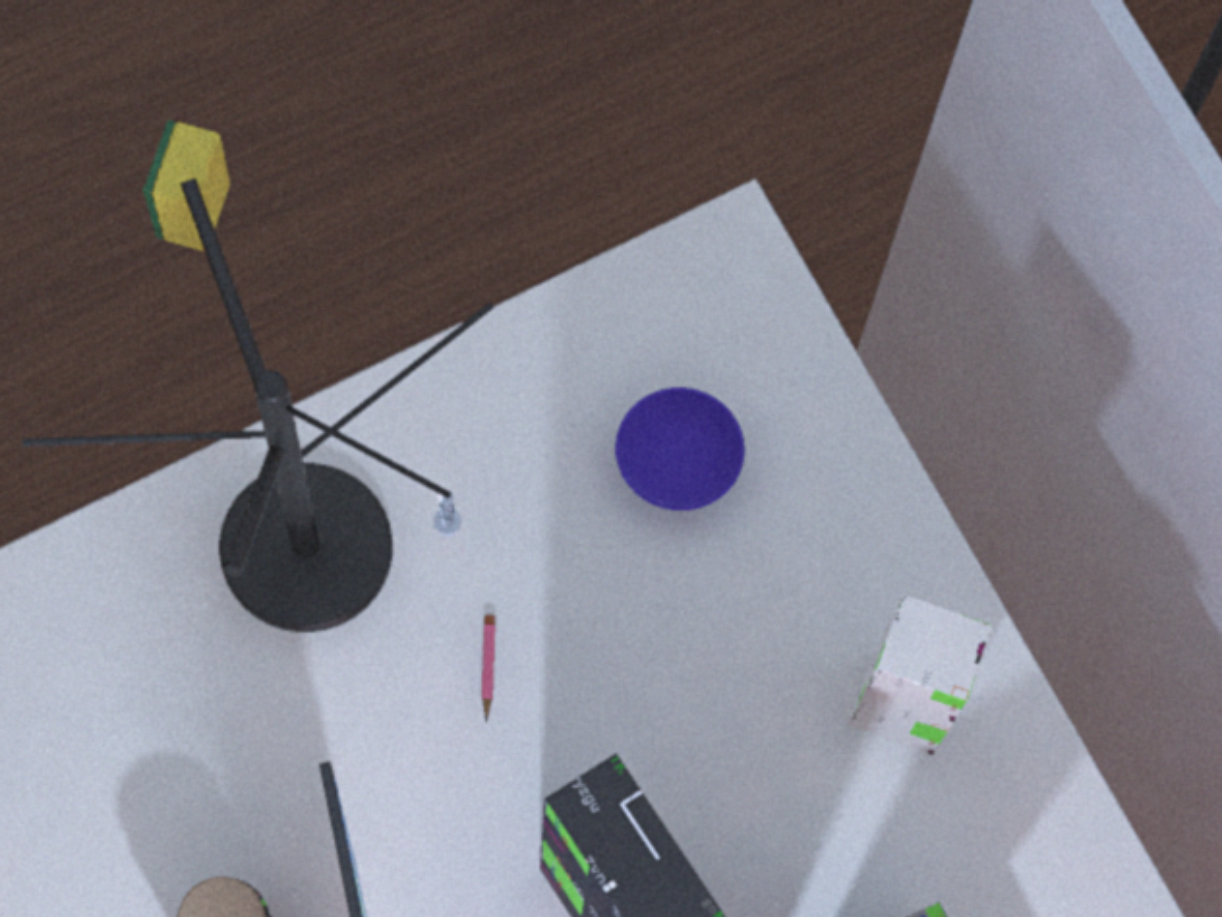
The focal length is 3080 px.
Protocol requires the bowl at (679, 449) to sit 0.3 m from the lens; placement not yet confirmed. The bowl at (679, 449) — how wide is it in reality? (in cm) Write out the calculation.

Depth ≈ 244.8 cm
Edges: (615, 448), (743, 448)
Apparent size = 743 - 615 = 128 px
Actual size = depth × apparent size / focal length = 244.8 × 128 / 3080 = 10.2 cm
